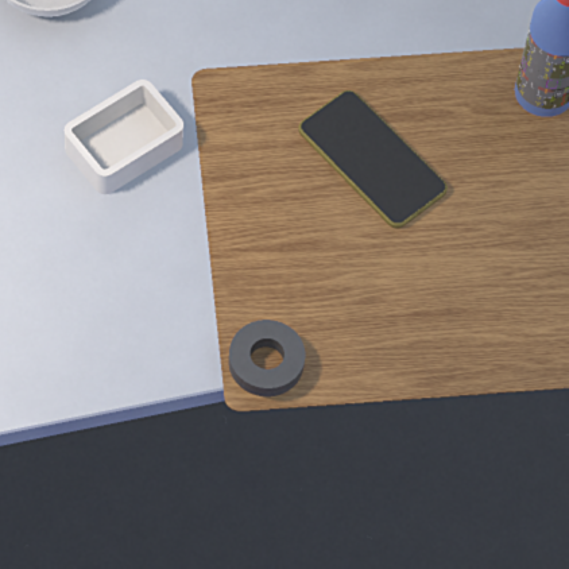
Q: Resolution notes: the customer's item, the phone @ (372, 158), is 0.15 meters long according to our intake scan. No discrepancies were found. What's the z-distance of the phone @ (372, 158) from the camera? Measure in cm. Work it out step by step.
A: Physical size ≈ 15.0 cm (as stated)
Edge pixels: (321, 107), (424, 210)
Size in the image = √((424 - 321)² + (210 - 107)²) = 146 px
Focal length ≈ 2640 px
Depth = focal length · physical size / size in the image = 2640 · 15.0 / 146 = 271.2 cm
